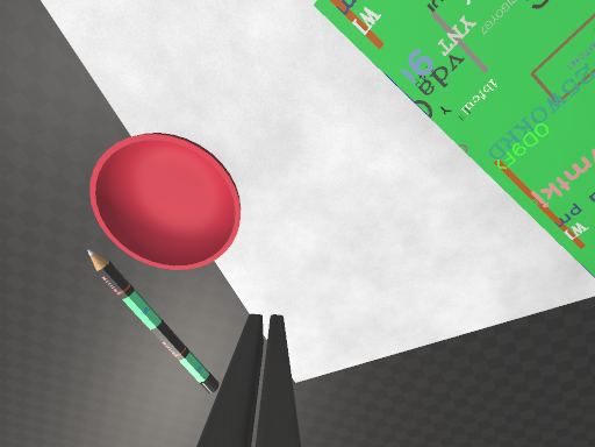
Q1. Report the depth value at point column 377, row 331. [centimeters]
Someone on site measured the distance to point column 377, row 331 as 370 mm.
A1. 37 cm

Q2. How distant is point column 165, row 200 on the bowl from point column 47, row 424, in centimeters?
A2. roughly 34.5 cm

